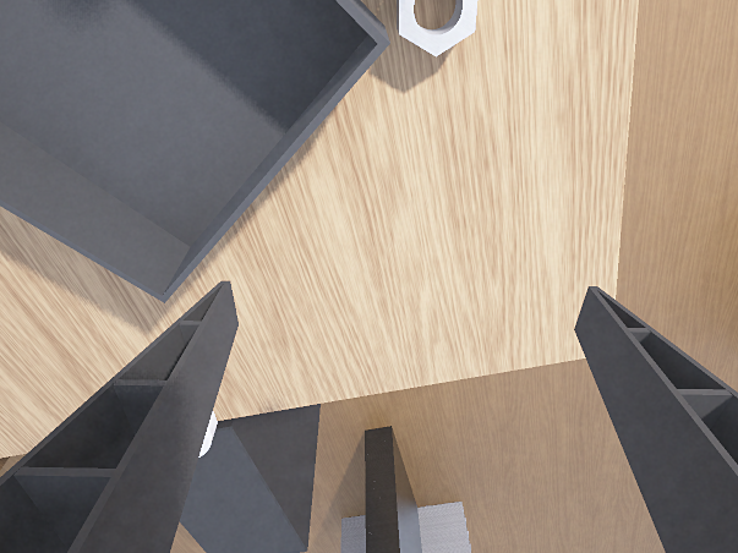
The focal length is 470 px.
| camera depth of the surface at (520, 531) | 235.4 centimetres |
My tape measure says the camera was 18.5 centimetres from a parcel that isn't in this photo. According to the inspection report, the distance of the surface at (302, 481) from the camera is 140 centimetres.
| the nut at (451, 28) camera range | 24.1 centimetres |
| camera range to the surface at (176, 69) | 26.5 centimetres |
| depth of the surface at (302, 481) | 140 centimetres |
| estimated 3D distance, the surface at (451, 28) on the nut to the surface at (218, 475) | 112.6 centimetres |
